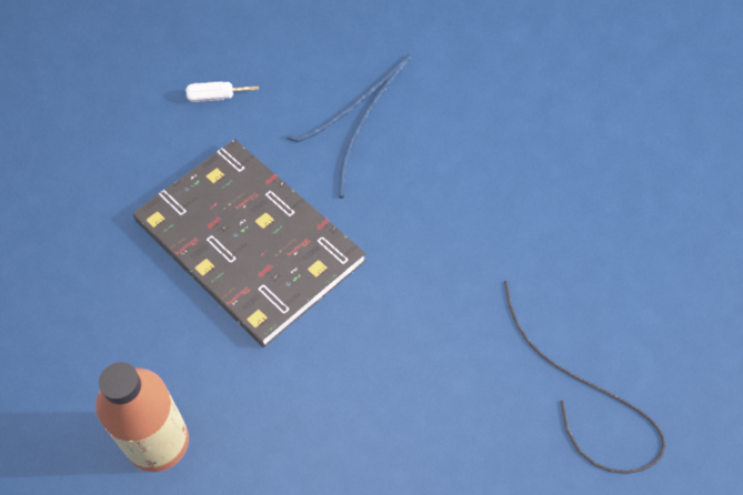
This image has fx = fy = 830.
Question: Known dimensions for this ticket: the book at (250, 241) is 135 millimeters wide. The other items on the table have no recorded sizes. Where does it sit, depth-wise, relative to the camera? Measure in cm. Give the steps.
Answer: True span = 13.5 cm (given)
Edges: (201, 285), (294, 191)
Span in pixels = sqrt((294 - 201)^2 + (285 - 191)^2) = 132 px
Distance = focal length * true span / span in pixels = 830 * 13.5 / 132 = 84.9 cm
